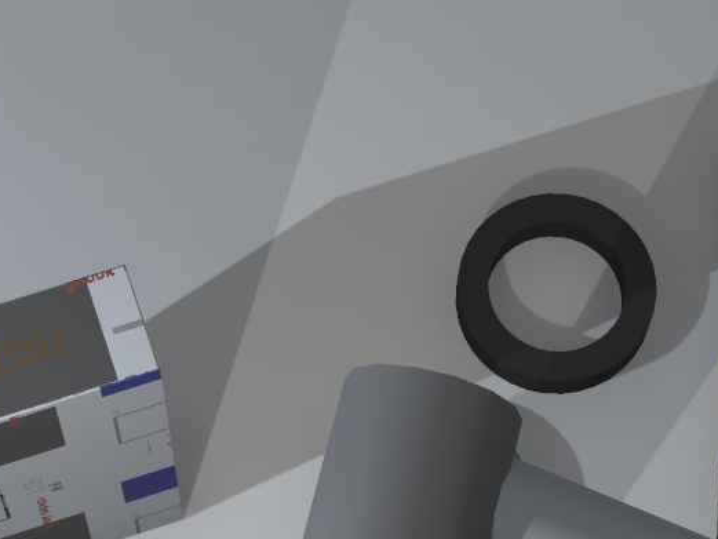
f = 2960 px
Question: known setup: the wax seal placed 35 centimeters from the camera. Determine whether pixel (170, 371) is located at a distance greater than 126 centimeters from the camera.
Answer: yes

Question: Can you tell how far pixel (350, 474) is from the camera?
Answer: 104.4 centimeters

